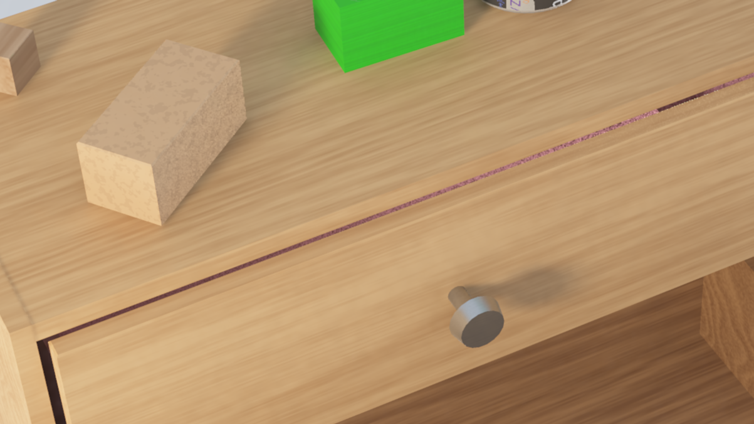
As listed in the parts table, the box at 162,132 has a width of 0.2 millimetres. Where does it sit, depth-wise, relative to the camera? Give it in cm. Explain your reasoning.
0.2 millimetres can't be right, so I'll go by the picture.
Physical span ≈ 5.5 cm
Endpoints: (118, 95), (208, 166)
Apparent span = √((208 − 118)² + (166 − 95)²) = 115 px
Focal length ≈ 2230 px
Distance from the camera = focal length × physical span ÷ apparent span = 2230 × 5.5 ÷ 115 = 106.7 cm
